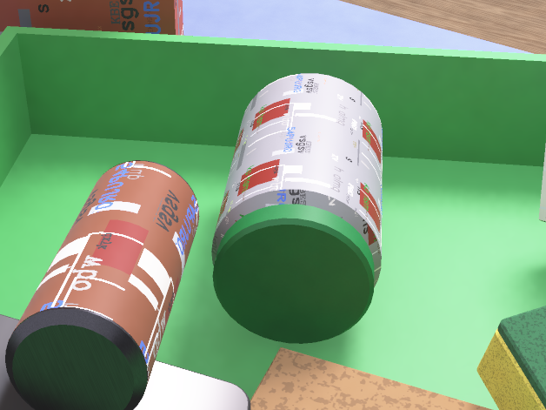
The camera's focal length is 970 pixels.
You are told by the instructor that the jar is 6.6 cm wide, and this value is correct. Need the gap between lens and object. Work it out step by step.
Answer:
True size ≈ 6.6 cm (from the question)
Edge pixels: (220, 207), (380, 209)
Apparent size = √((380 - 220)² + (209 - 207)²) = 160 px
Depth = focal length · true size / apparent size = 970 · 6.6 / 160 = 40.0 cm
